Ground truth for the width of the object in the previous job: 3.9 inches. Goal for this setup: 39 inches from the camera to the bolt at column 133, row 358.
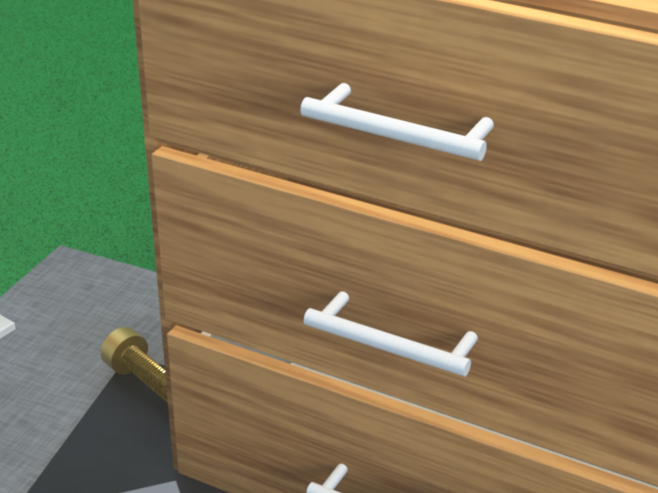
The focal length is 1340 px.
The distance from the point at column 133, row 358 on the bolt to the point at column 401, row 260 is 15.3 inches.
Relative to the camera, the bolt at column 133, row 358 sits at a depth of 45.3 inches.
